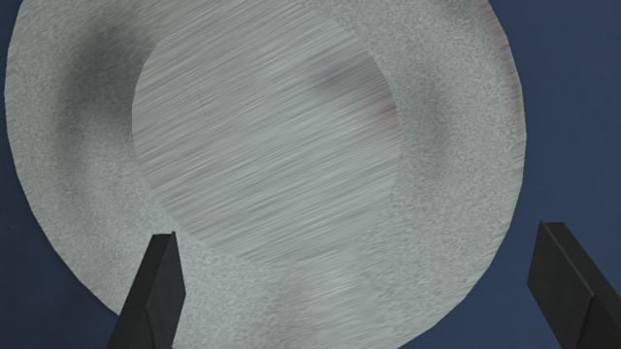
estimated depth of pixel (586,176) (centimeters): 21
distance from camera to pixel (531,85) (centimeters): 20
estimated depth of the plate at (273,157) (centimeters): 23
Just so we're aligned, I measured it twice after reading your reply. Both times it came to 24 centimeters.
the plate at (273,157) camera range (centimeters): 24
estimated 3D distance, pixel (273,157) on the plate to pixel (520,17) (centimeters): 11
